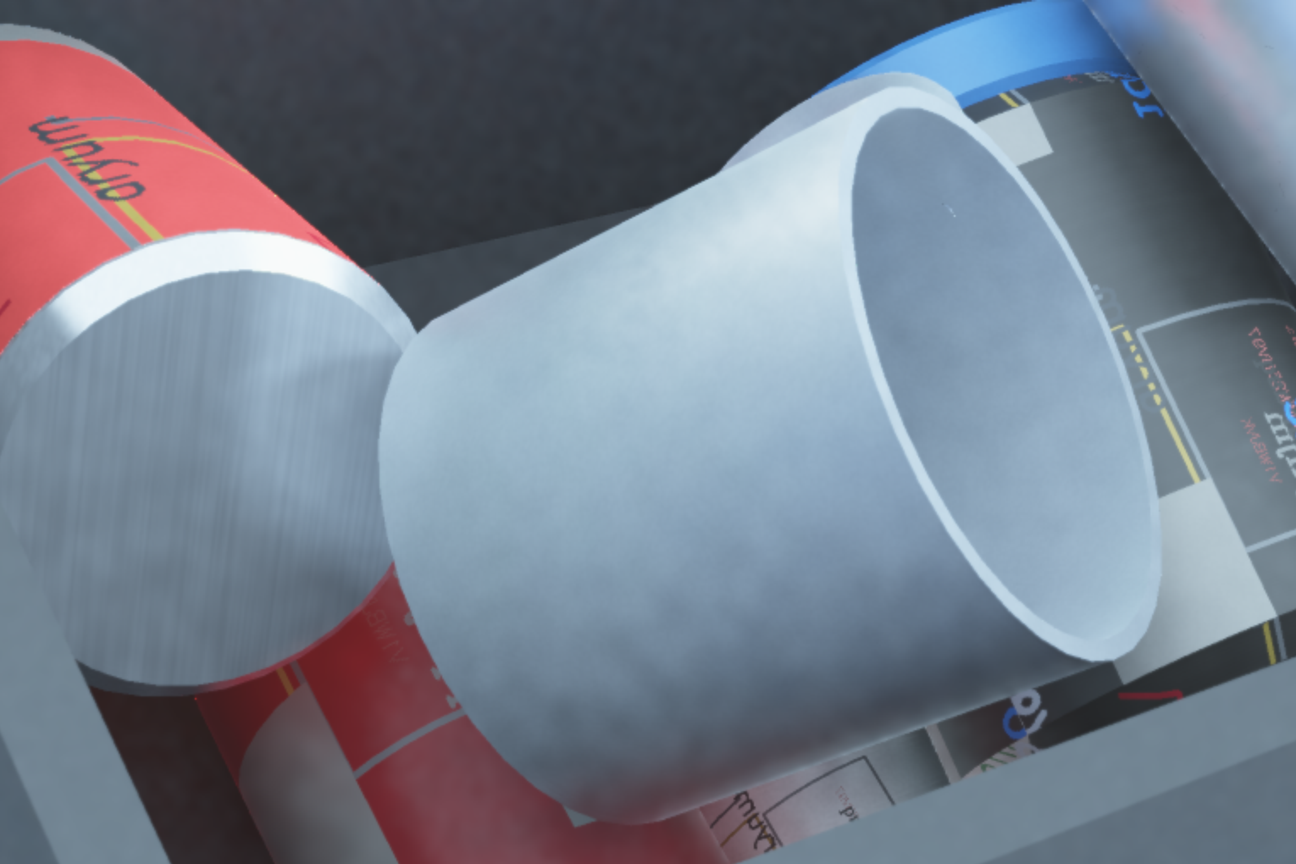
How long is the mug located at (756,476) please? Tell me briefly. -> It's 4.5 in long.
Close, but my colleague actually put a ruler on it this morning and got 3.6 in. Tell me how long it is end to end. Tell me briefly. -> 3.6 in end to end.
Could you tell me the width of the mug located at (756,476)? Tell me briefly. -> 2.5 in
